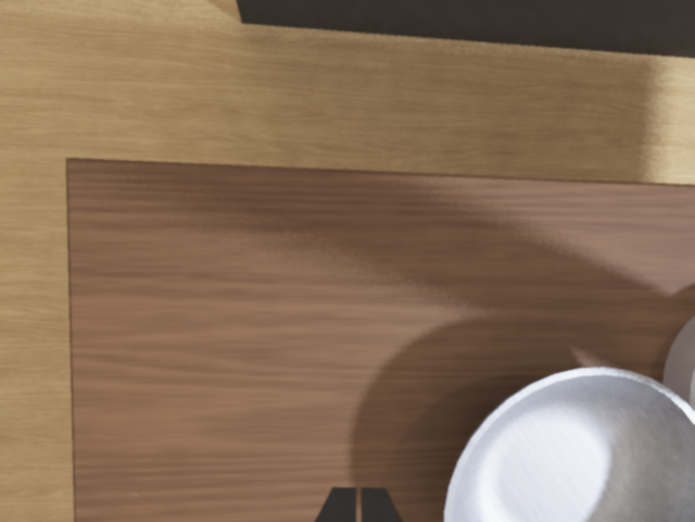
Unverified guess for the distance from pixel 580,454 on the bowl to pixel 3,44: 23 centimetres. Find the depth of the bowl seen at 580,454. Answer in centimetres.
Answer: 23.9
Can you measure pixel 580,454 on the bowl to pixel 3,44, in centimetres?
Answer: 111.5
